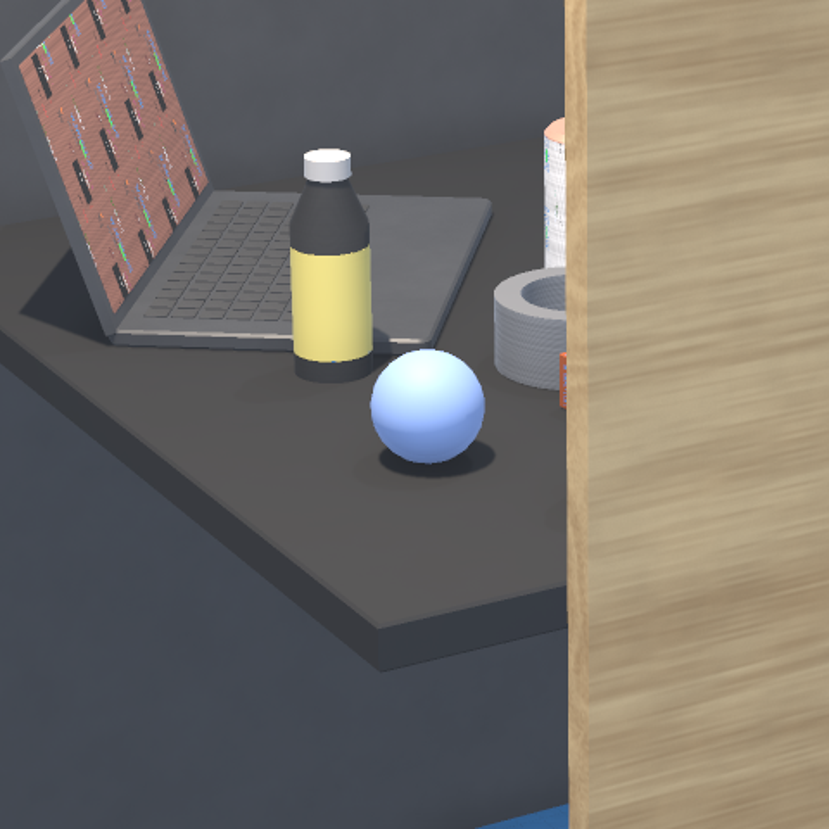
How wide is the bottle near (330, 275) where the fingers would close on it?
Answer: 0.05 metres.
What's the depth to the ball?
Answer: 2.07 metres.
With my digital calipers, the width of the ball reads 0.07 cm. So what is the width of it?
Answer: 0.07 cm can't be right. It looks like about 0.07 metres.
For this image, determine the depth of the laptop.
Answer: 2.48 metres.
